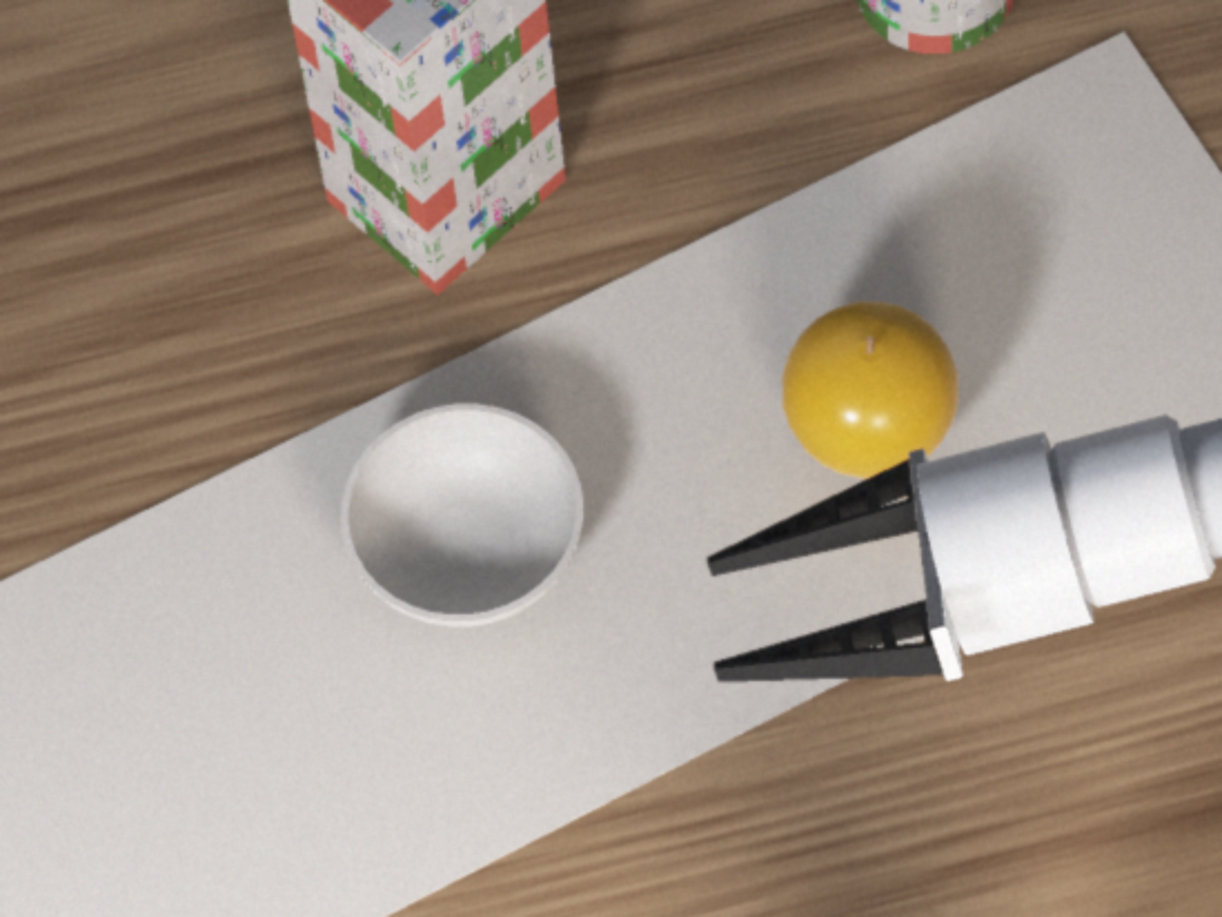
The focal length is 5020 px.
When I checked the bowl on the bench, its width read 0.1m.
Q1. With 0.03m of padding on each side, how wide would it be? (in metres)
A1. That would be 0.16m.

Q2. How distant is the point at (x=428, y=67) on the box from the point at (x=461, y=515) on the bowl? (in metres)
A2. It comes to 0.2m.

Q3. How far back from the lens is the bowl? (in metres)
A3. 2.11m.

